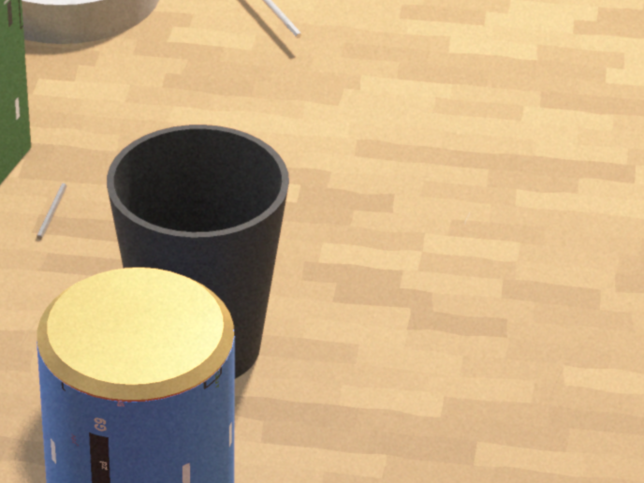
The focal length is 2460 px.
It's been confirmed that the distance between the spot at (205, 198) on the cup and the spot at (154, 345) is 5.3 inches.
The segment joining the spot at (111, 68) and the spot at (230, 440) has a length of 11.1 inches.
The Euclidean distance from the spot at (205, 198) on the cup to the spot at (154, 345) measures 5.3 inches.
